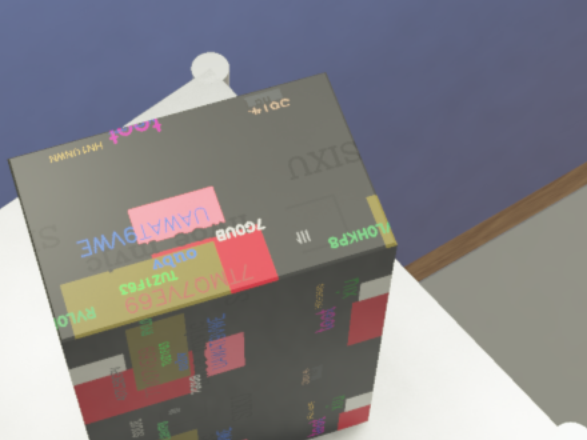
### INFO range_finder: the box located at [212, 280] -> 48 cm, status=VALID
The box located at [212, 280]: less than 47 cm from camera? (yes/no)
No.

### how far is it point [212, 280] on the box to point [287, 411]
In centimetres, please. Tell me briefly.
It comes to 12 cm.

